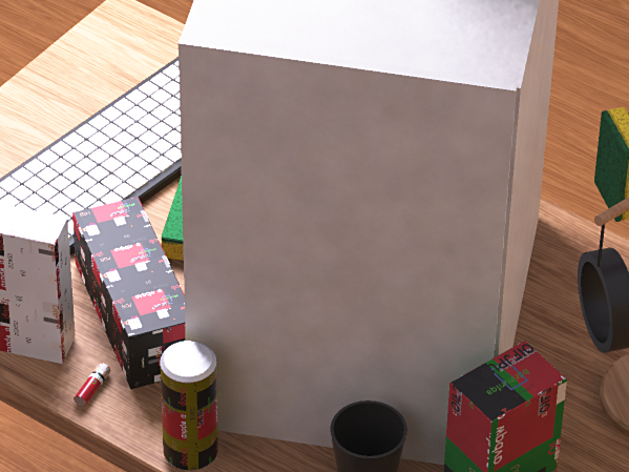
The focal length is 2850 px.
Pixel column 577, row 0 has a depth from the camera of 14 feet.
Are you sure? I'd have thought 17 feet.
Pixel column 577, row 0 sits 14 feet from the camera.
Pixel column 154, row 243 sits 9 feet from the camera.
